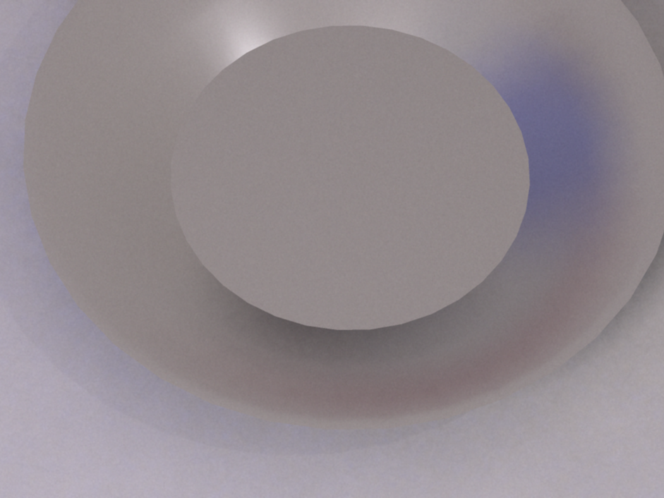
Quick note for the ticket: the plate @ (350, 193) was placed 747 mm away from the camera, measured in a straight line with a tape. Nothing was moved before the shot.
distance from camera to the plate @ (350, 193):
747 mm
